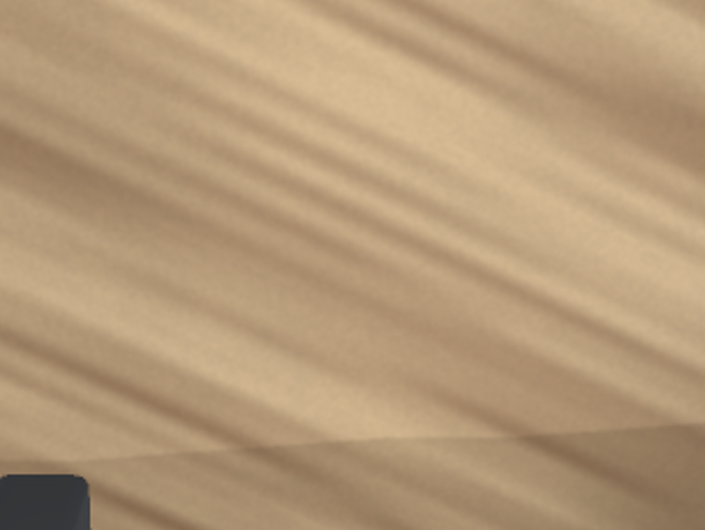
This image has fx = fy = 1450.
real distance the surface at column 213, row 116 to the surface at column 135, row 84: 0.008 metres
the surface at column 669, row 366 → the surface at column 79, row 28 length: 0.067 metres
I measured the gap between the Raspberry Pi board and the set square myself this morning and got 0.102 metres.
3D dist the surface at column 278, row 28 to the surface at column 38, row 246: 0.032 metres
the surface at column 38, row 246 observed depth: 0.142 metres
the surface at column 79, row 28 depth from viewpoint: 0.136 metres
